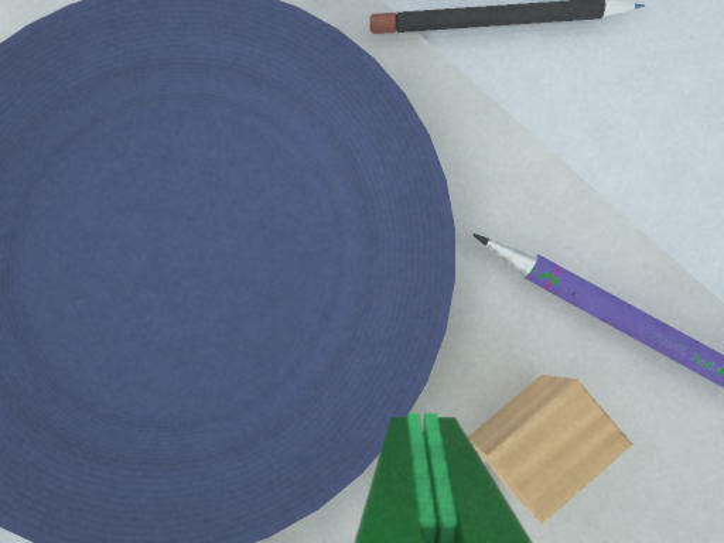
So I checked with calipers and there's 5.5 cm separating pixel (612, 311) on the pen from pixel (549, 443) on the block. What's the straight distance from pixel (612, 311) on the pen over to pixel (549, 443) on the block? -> 5.5 cm
